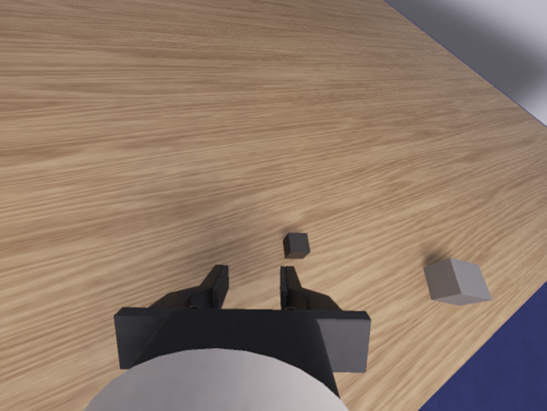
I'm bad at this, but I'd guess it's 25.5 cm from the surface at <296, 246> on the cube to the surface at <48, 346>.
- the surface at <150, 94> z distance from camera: 30.9 cm
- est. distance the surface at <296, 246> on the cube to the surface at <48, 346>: 19.8 cm
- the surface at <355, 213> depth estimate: 29 cm
